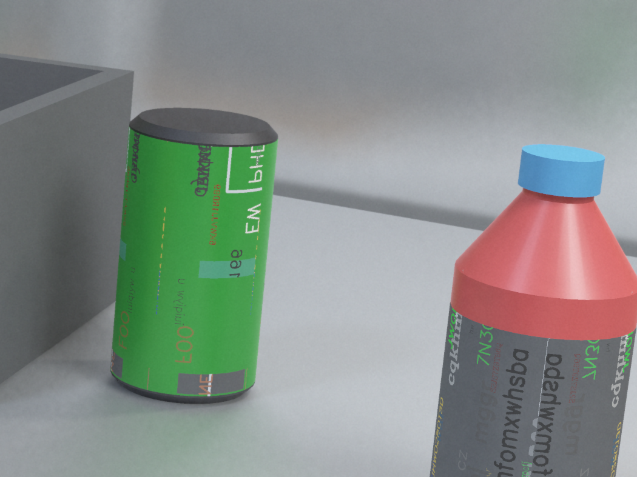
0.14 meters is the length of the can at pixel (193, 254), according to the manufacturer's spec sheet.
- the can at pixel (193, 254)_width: 0.069 meters.
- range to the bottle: 0.761 meters.
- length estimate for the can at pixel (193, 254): 0.14 meters.
